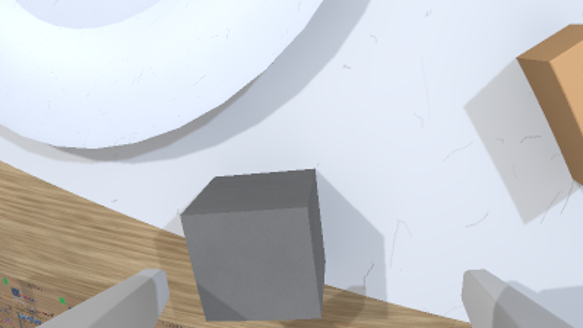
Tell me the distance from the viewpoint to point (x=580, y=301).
around 17.8 cm

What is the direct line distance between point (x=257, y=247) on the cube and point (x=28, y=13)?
around 14.5 cm

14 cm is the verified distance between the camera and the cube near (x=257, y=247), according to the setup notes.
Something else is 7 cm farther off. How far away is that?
21 cm

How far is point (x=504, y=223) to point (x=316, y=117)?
around 9.3 cm

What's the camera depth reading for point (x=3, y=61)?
around 16.6 cm

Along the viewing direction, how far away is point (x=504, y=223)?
around 17.2 cm

